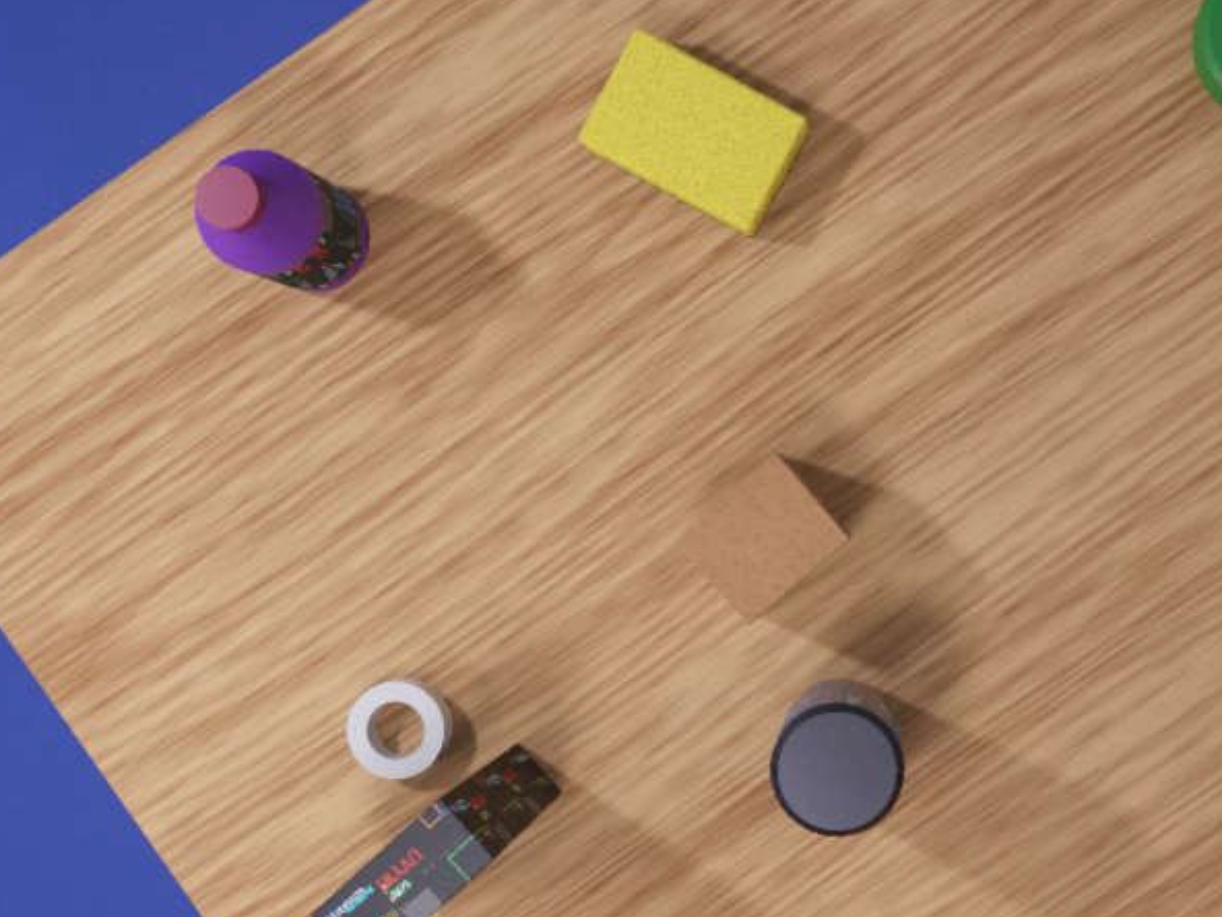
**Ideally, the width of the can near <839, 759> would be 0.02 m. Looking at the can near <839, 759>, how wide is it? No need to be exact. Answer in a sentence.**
The width of the can near <839, 759> is 0.06 m.

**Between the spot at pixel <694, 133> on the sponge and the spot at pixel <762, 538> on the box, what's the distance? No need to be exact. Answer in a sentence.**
The distance from the spot at pixel <694, 133> on the sponge to the spot at pixel <762, 538> on the box is 0.22 m.

